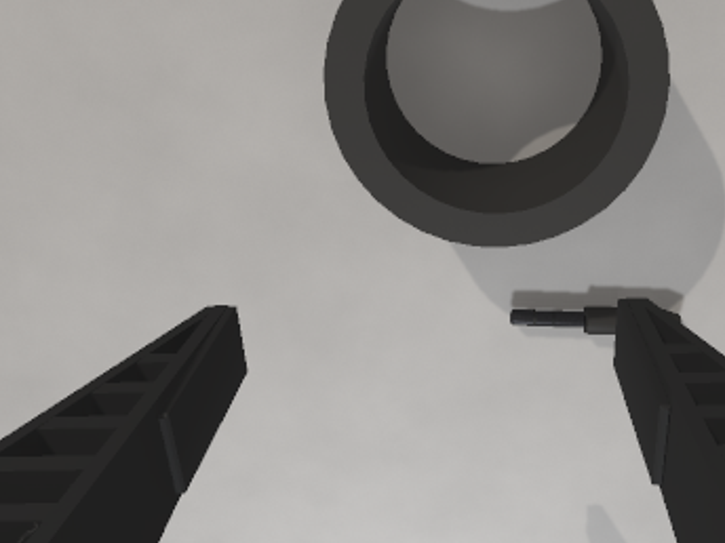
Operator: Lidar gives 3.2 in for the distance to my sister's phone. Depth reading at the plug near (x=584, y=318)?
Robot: Roughly 10.2 in
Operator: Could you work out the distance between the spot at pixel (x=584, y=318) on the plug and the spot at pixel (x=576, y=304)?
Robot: Roughly 0.3 in
